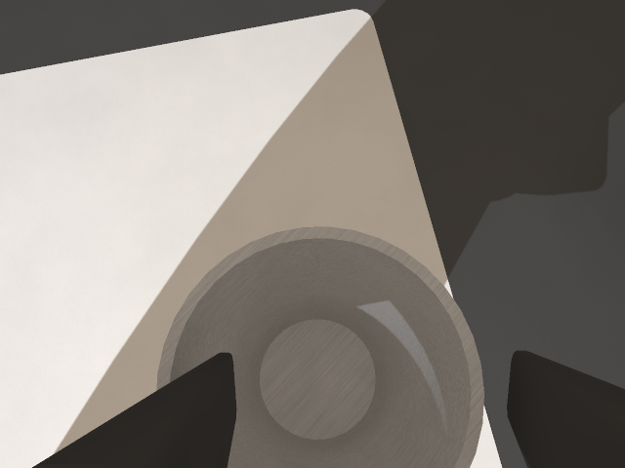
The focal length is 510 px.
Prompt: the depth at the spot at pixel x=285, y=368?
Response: about 20.3 cm

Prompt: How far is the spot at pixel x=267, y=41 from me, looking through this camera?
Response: about 24.7 cm

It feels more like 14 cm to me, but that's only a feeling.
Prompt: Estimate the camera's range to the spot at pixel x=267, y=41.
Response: about 24.7 cm

